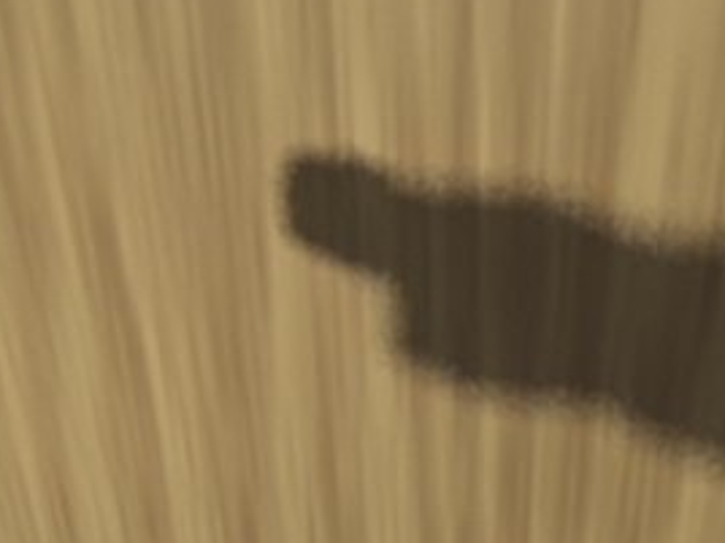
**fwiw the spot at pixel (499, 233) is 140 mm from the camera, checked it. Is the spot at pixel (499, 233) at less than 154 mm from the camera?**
Yes

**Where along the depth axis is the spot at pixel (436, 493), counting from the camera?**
161 mm

